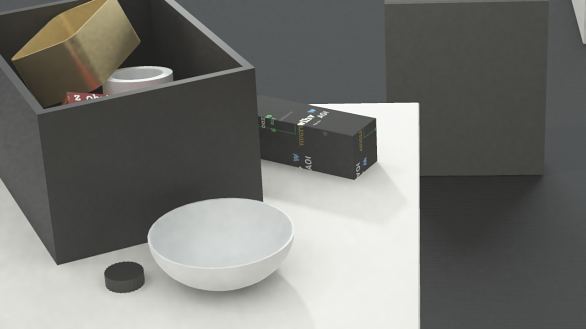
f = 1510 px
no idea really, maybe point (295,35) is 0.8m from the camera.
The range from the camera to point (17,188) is 2.1m.
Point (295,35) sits 5m from the camera.
